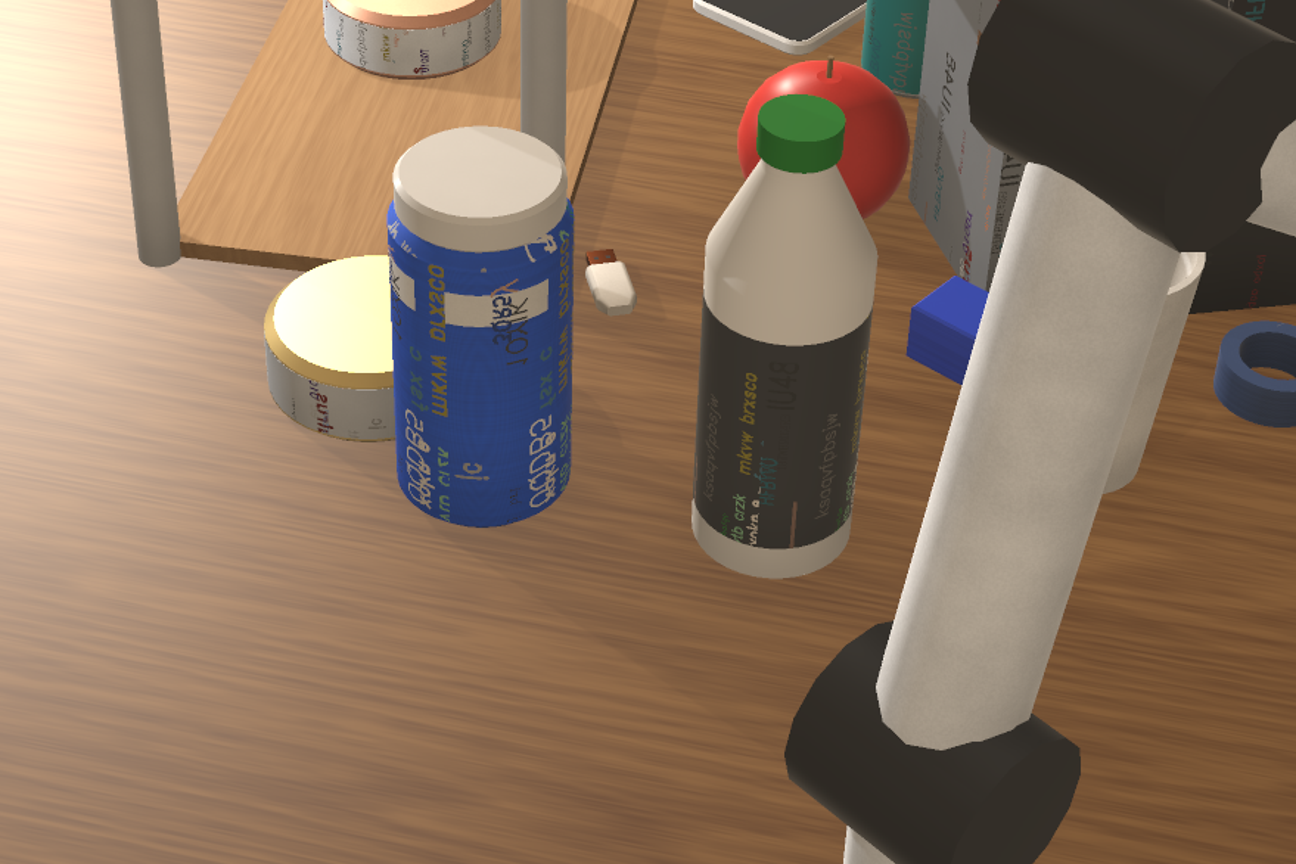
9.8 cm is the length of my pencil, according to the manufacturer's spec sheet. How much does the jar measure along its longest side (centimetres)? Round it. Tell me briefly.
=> 15 cm.
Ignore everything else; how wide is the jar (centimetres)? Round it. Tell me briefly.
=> roughly 7 cm
